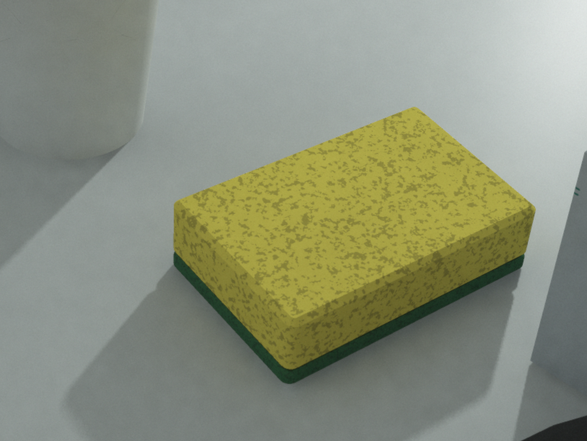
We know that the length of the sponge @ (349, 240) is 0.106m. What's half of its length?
0.053m

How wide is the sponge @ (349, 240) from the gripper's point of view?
about 0.071m

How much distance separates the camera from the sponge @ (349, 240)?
about 0.445m

